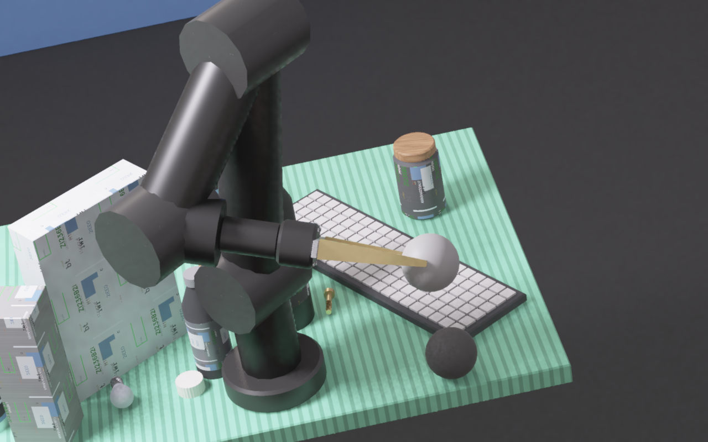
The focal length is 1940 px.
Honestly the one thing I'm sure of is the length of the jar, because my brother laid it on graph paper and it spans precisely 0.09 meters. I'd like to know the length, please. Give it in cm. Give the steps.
Actual size = 9.0 cm, as given
There's nothing to calculate: the length is 9.0 cm.
